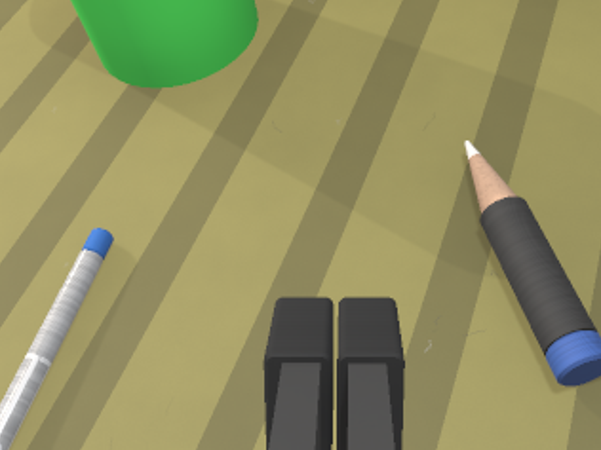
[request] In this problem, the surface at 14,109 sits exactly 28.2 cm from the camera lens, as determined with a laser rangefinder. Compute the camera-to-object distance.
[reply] 28.2 cm
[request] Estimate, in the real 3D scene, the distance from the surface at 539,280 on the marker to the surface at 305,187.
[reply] 8 cm
